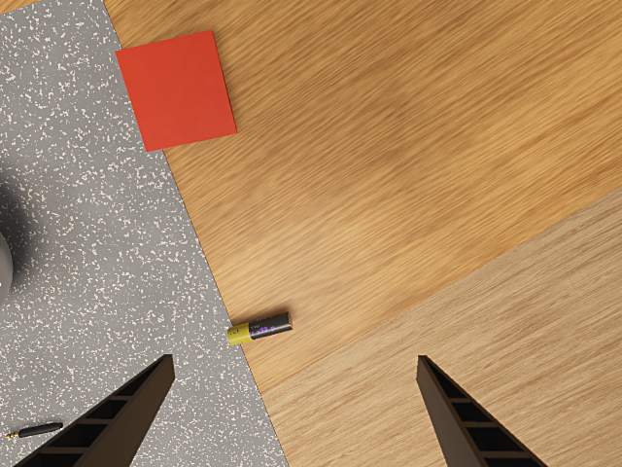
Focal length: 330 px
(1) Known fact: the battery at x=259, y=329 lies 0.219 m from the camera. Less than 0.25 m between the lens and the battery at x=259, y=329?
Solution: Yes.
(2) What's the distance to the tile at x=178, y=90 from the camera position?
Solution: 0.19 m from the camera.
